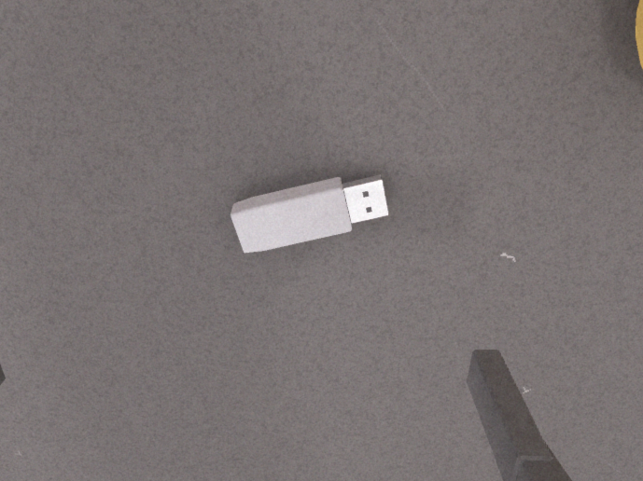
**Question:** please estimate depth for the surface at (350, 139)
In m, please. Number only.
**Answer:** 0.147

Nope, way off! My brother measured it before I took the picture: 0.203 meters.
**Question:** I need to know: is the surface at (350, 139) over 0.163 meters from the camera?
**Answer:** yes

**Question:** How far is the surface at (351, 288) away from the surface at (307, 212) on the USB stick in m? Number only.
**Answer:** 0.054

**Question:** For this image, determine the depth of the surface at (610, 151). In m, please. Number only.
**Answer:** 0.209

